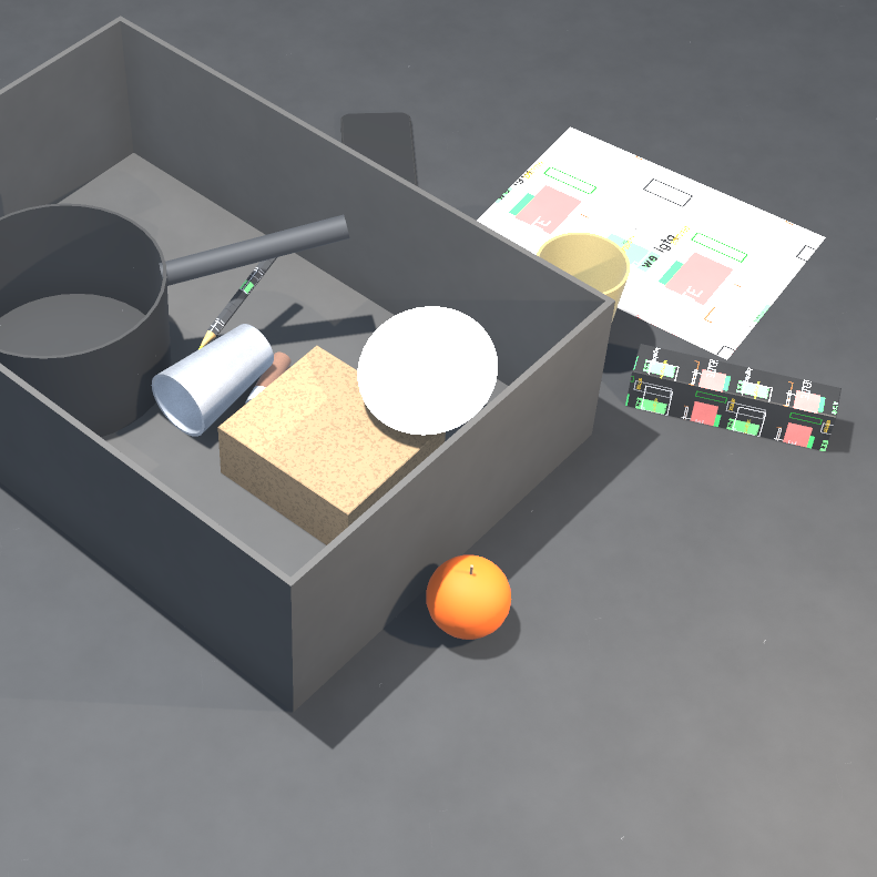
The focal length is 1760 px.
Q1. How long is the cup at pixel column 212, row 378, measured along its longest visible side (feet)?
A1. 0.4 ft.

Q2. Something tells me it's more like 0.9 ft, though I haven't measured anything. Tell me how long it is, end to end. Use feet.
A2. 0.4 ft.

